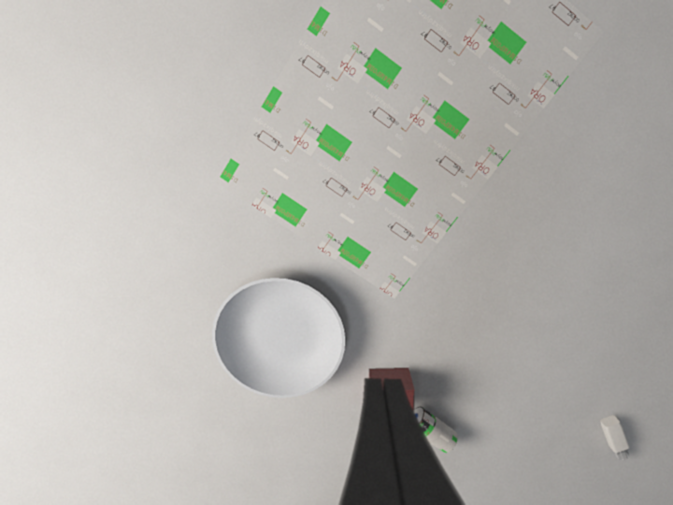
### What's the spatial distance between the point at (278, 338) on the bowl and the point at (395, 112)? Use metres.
It comes to 0.253 m.

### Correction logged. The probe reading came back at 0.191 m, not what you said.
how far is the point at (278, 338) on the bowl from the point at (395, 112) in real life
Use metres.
I'll go with the given 0.191 m.

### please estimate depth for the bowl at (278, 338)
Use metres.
The depth is 0.331 m.

